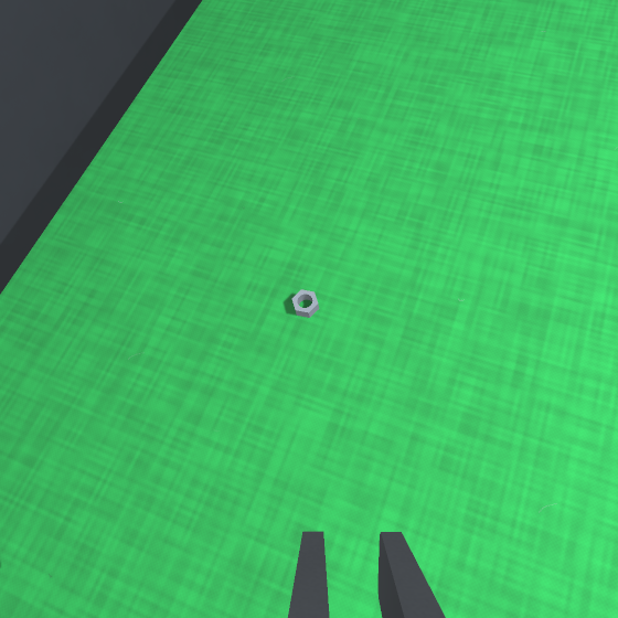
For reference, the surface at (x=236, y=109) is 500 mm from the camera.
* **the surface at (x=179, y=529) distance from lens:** 344 mm
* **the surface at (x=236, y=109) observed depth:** 500 mm
